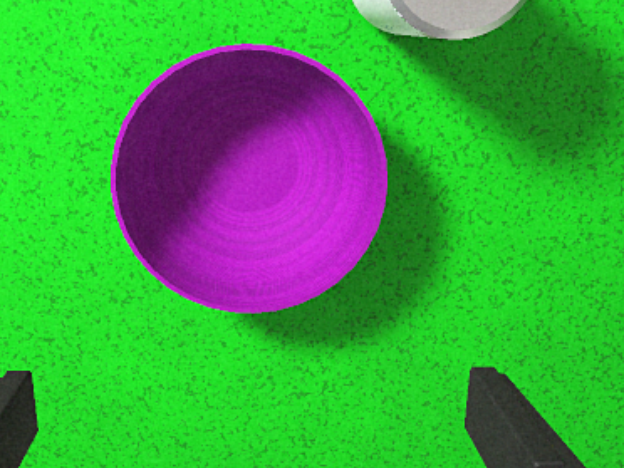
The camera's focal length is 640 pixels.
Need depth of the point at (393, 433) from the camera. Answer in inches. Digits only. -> 19.4
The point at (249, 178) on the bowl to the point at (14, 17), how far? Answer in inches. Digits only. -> 6.9
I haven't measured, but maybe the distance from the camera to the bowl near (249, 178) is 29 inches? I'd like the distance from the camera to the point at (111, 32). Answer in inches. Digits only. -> 15
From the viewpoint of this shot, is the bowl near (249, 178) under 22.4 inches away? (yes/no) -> yes
